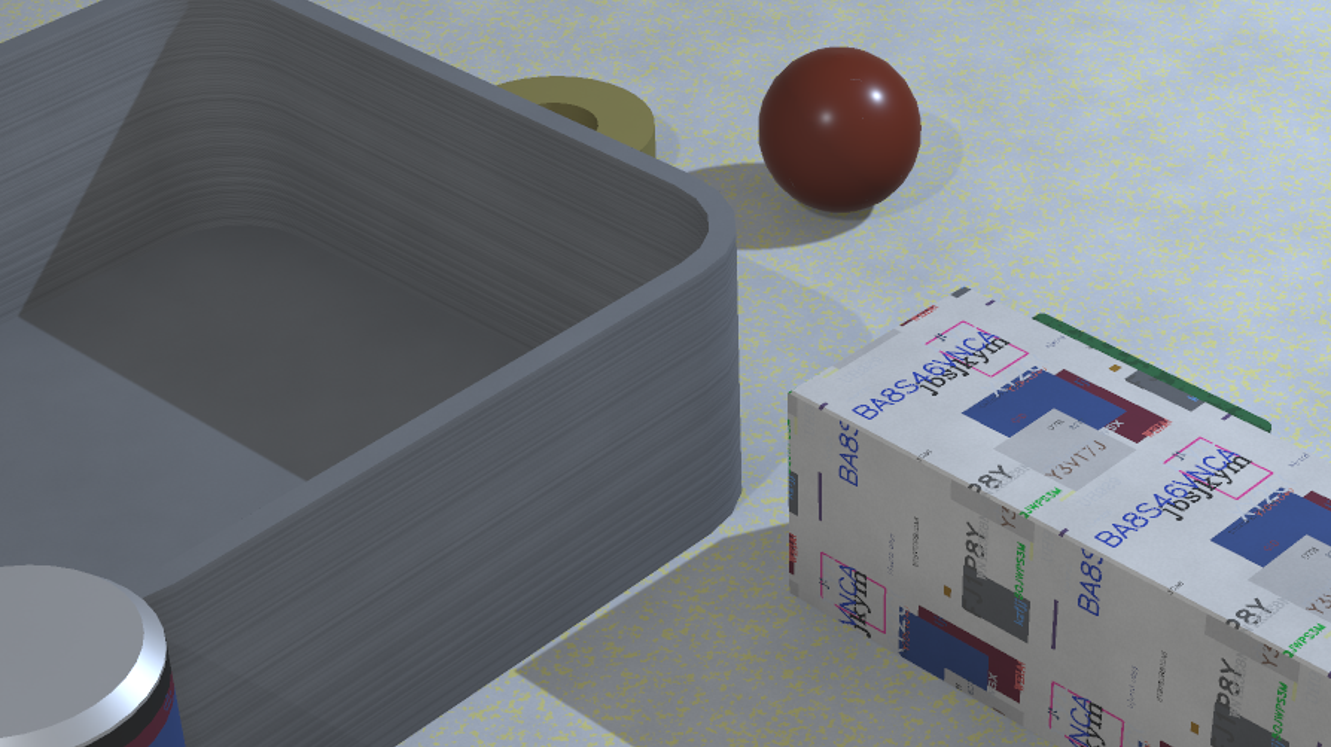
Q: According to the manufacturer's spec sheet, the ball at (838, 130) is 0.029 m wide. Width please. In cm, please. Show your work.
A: Real size ≈ 2.9 cm (as stated)
No estimate is needed, so the answer is 2.9 cm.
